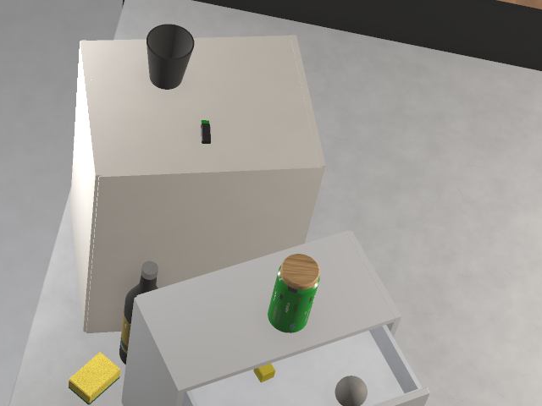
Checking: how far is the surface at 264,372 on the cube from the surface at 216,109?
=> roughly 0.48 meters
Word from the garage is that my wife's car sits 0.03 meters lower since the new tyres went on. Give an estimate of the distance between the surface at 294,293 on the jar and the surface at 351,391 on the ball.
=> roughly 0.22 meters
